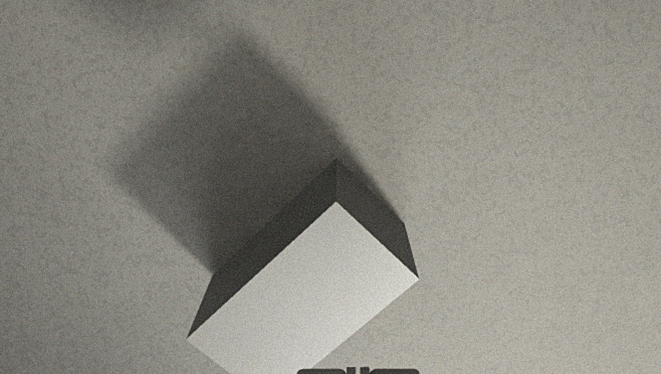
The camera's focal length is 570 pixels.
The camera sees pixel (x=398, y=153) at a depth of 20.4 centimetres.
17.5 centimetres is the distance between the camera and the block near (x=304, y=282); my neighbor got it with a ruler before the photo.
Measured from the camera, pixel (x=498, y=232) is 21.4 centimetres away.
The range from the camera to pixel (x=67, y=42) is 19.2 centimetres.
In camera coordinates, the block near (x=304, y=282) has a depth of 17.5 centimetres.
